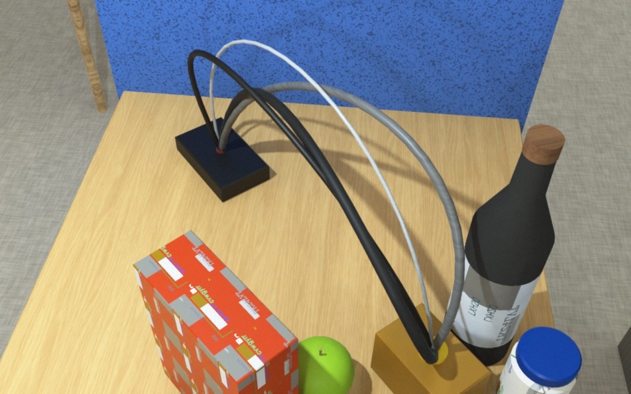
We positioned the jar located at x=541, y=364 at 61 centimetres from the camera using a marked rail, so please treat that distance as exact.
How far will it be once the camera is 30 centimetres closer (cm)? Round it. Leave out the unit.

31

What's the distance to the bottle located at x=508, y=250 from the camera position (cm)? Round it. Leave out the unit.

60

